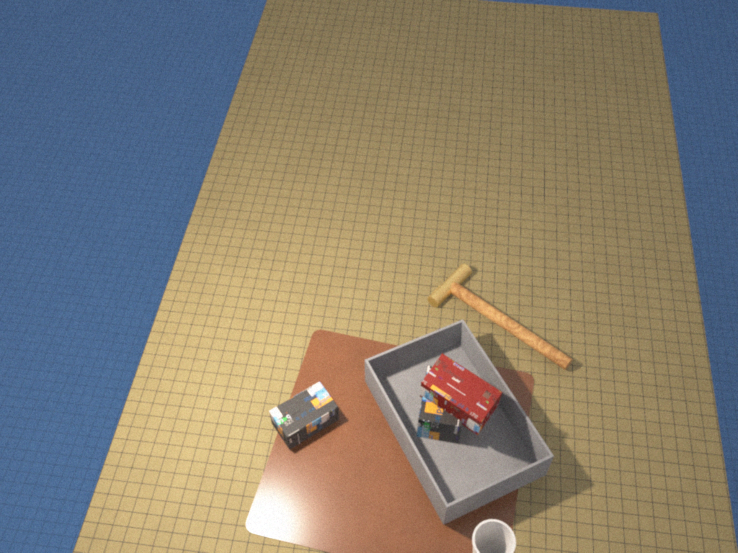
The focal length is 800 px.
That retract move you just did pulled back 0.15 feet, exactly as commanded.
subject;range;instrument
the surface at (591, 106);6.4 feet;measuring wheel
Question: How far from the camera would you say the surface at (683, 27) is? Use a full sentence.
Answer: Along the camera's viewing axis, the surface at (683, 27) is 10.7 feet out.

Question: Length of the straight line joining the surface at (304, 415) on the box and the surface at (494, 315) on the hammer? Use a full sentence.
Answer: From the surface at (304, 415) on the box to the surface at (494, 315) on the hammer it is 1.4 feet.

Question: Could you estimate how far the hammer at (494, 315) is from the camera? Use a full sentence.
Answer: The camera is separated from the hammer at (494, 315) by 5.1 feet.

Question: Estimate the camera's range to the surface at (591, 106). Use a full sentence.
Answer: In camera coordinates, the surface at (591, 106) has a depth of 6.4 feet.

